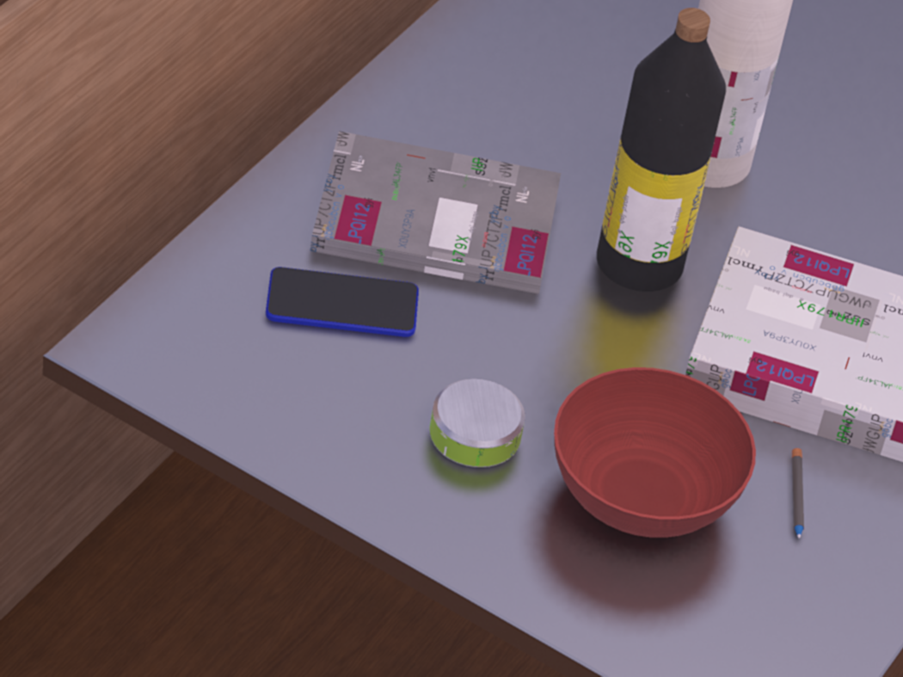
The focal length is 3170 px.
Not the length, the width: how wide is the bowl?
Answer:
Around 18 centimeters
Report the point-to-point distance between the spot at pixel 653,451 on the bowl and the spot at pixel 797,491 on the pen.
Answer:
Around 14 centimeters
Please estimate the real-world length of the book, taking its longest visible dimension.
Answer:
Around 22 centimeters
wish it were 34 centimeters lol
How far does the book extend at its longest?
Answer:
Around 22 centimeters
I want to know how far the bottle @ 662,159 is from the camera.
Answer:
Around 297 centimeters
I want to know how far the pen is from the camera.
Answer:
Around 292 centimeters
